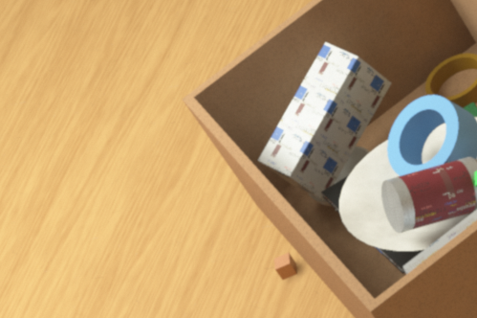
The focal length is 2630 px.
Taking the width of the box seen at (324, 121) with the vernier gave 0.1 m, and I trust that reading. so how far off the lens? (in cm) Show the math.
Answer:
True span ≈ 10.0 cm (as stated)
Opposite edges: (292, 101), (357, 139)
Apparent span = √((357 - 292)² + (139 - 101)²) = 75 px
Depth = focal length · true span / apparent span = 2630 · 10.0 / 75 = 350.7 cm
